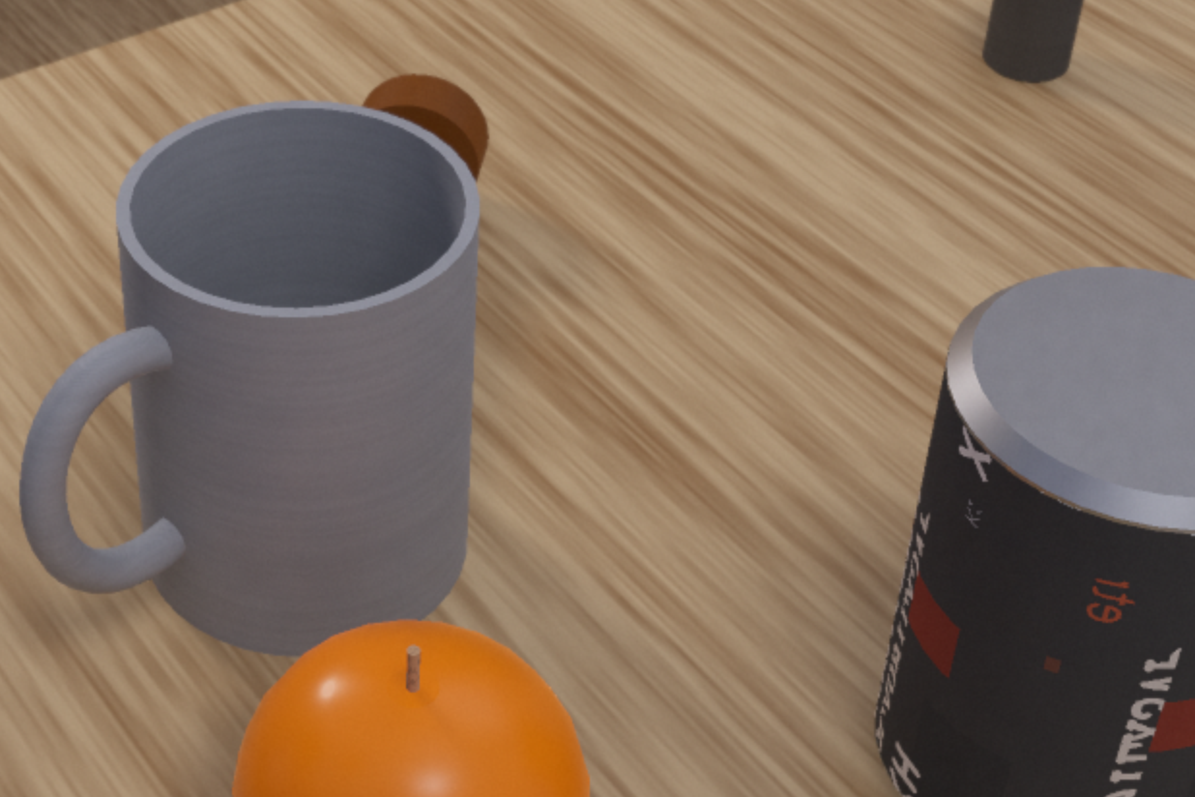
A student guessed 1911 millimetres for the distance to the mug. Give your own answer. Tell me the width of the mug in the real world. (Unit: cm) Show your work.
Distance from the camera ≈ 48.2 cm
Endpoints: (66, 370), (472, 385)
Apparent size = √((472 - 66)² + (385 - 370)²) = 406 px
Focal length ≈ 2270 px
Real size = distance from the camera × apparent size / focal length = 48.2 × 406 / 2270 = 8.6 cm
